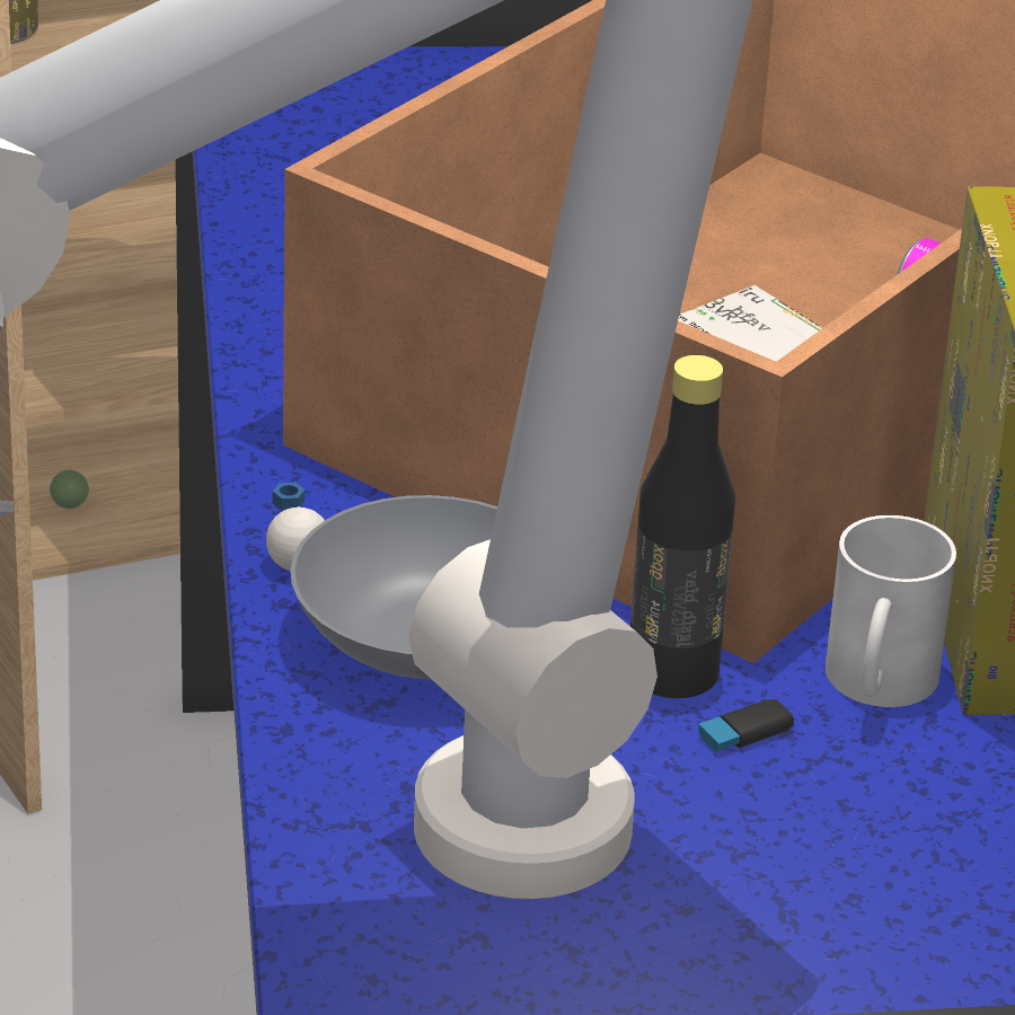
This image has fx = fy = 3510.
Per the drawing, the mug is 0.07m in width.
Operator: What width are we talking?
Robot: 0.07m
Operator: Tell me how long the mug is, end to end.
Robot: 0.12m end to end.
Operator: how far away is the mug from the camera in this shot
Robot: 2.11m from the camera.
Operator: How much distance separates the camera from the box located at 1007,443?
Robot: The depth is 2.05m.
